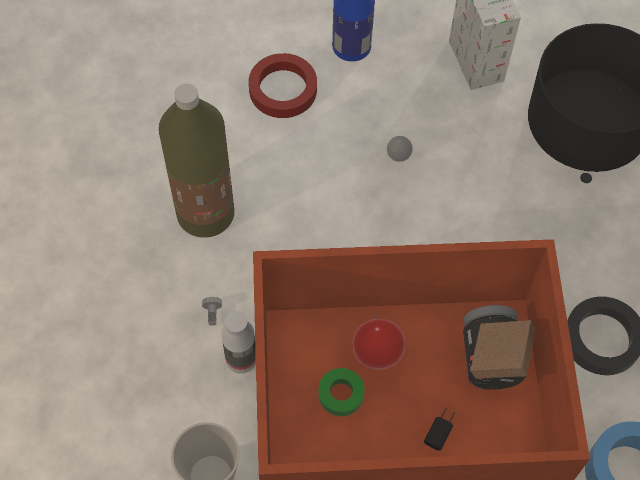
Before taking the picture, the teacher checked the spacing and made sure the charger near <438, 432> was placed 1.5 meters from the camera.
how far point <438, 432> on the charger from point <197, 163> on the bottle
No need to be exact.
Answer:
A straight line from point <438, 432> on the charger to point <197, 163> on the bottle would be 0.5 meters long.
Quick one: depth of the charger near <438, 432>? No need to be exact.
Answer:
The charger near <438, 432> sits 1.5 meters from the camera.
